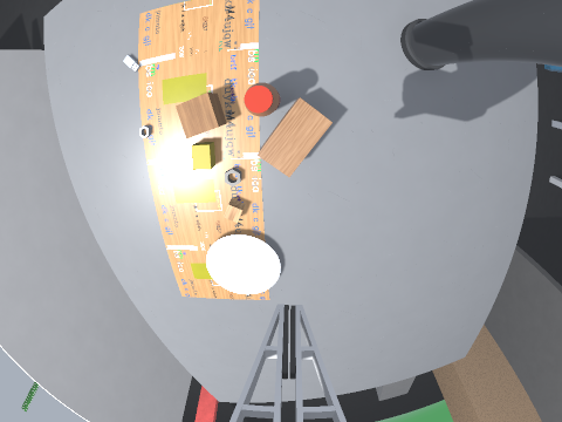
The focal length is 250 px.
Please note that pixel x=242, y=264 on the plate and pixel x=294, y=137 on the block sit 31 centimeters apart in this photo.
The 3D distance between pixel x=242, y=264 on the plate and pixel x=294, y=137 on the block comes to 31 centimeters.
